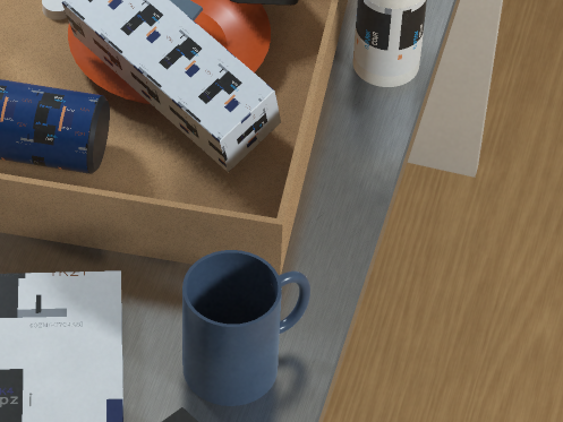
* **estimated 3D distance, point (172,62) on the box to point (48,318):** 0.28 meters
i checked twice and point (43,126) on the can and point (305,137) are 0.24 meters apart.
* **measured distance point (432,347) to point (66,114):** 0.86 meters
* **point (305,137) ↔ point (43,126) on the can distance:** 0.24 meters
